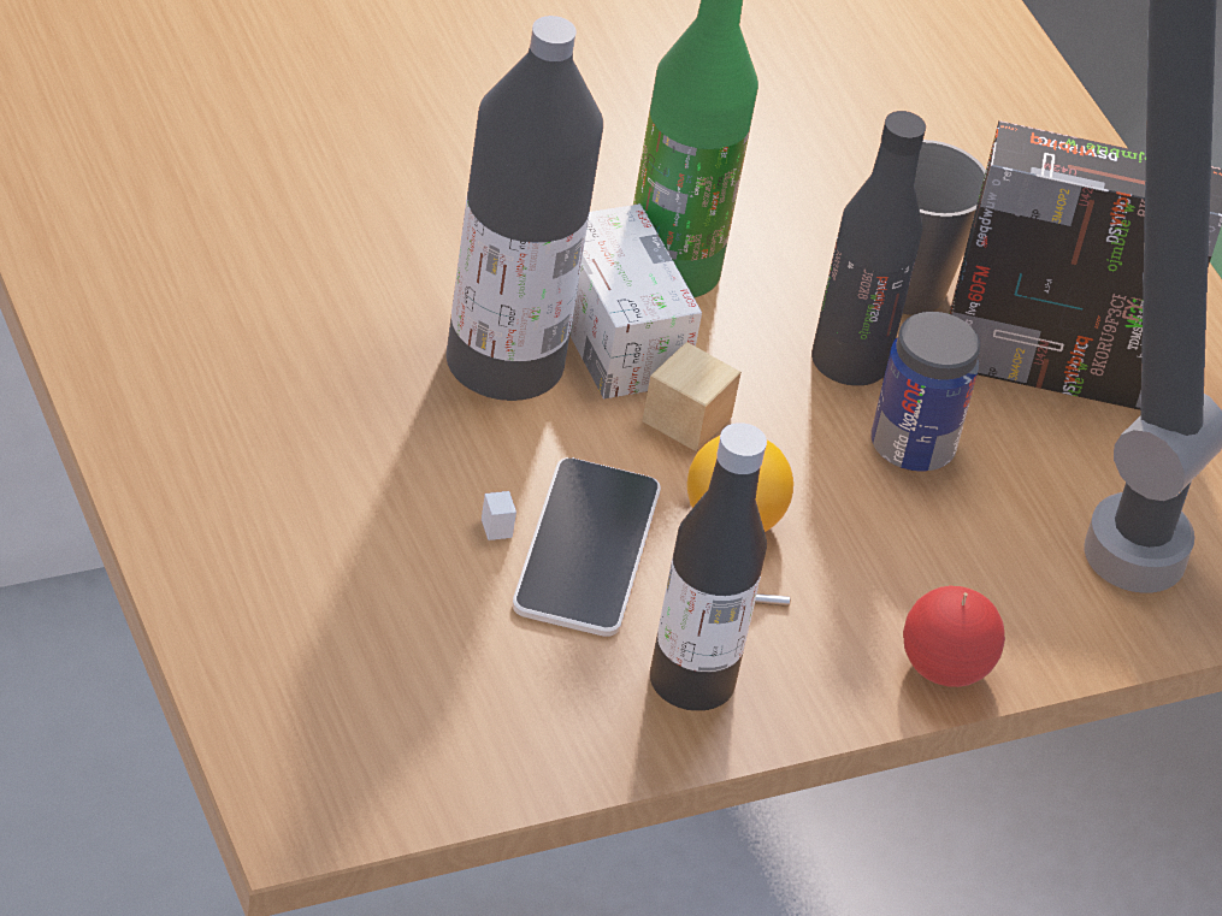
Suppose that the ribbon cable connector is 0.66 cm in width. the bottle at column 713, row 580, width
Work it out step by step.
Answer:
Depth ≈ 245.5 cm
Edges: (672, 556), (760, 576)
Apparent size = √((760 − 672)² + (576 − 556)²) = 90 px
Focal length ≈ 3730 px
True size = depth × apparent size / focal length = 245.5 × 90 / 3730 = 5.9 cm
